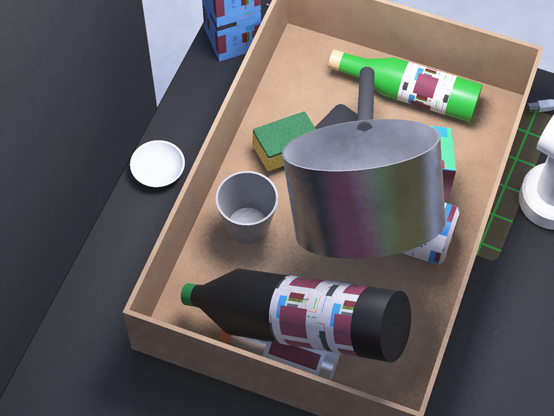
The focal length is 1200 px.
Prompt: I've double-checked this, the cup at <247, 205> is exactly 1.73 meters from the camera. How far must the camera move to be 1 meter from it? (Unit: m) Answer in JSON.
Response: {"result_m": 0.73}

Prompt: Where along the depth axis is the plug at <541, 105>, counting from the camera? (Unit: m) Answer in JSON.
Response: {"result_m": 1.81}

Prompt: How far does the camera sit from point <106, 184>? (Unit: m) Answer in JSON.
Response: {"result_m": 2.31}

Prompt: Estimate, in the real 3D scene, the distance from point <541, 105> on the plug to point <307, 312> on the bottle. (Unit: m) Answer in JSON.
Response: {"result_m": 0.57}

